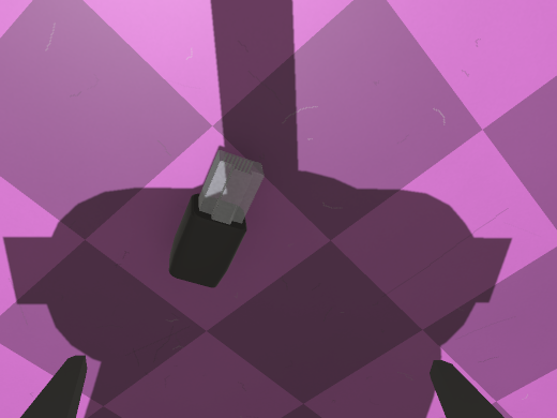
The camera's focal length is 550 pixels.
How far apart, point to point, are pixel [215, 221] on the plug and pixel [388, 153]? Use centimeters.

5

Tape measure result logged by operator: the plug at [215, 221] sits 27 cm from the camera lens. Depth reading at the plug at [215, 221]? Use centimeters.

27

